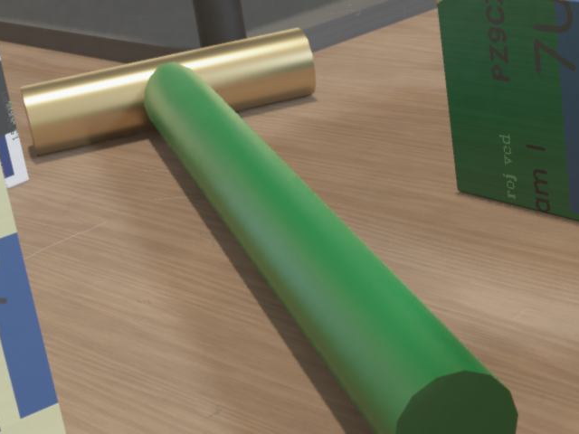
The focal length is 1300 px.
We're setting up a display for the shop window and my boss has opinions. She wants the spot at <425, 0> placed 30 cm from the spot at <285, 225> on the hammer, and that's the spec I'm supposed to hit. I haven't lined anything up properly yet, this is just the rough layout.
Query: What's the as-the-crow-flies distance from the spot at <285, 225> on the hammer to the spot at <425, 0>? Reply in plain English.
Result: Straight-line distance, the spot at <285, 225> on the hammer to the spot at <425, 0>: 32 cm.
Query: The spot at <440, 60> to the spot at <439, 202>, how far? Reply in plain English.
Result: The straight-line distance between the spot at <440, 60> and the spot at <439, 202> is 16 cm.
